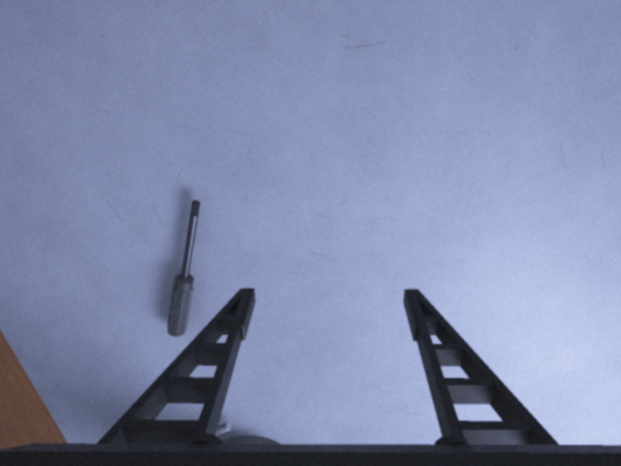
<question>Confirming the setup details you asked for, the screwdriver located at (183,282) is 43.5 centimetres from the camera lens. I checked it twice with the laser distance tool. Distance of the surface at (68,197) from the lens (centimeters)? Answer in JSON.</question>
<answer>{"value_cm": 41.6}</answer>
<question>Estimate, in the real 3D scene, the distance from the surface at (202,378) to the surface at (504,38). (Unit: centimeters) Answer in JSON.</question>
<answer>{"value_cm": 35.7}</answer>
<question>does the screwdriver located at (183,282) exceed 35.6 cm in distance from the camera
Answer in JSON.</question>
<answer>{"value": true}</answer>
